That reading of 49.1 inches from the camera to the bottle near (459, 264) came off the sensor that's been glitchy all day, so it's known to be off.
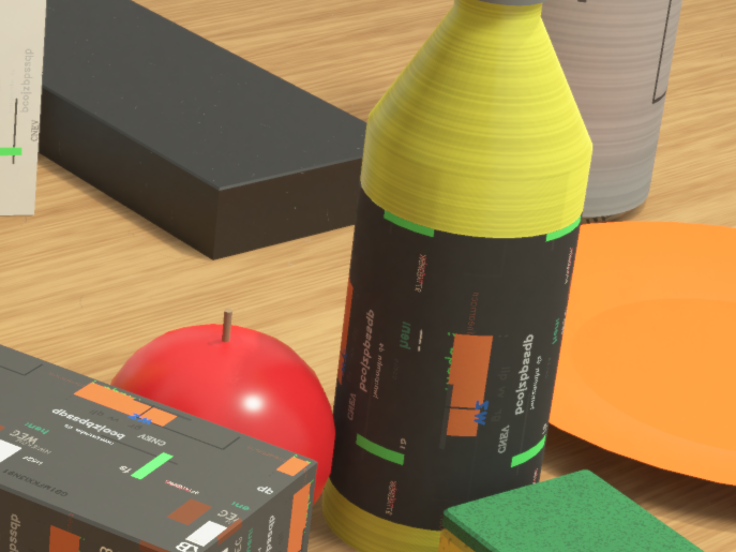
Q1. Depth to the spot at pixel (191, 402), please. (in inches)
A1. About 27.9 inches.

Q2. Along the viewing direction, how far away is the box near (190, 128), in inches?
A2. About 38.6 inches.

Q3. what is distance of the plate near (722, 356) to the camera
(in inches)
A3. About 35.6 inches.

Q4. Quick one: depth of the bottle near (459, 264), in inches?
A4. About 27.7 inches.

